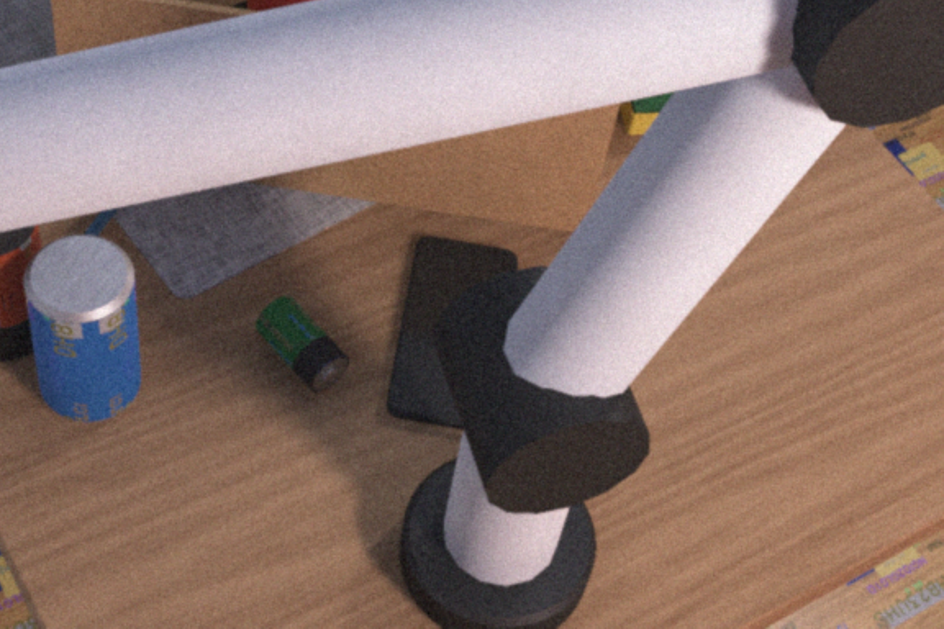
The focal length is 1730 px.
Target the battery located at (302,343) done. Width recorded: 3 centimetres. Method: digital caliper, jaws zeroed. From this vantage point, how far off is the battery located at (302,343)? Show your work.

Actual size ≈ 3.0 cm (your figure)
Edges: (283, 359), (318, 328)
Size in the image = √((318 − 283)² + (359 − 328)²) = 47 px
Distance = focal length × actual size / size in the image = 1730 × 3.0 / 47 = 110.4 cm
